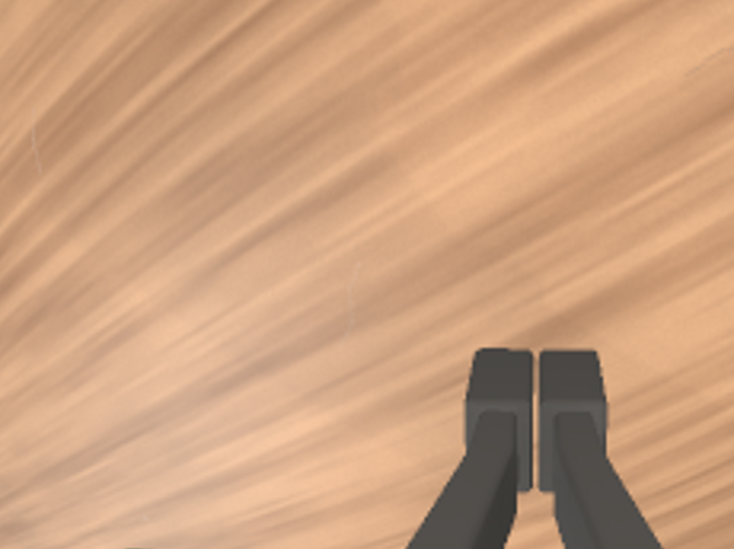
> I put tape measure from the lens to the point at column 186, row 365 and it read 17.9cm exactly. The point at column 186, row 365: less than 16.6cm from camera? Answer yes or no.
No
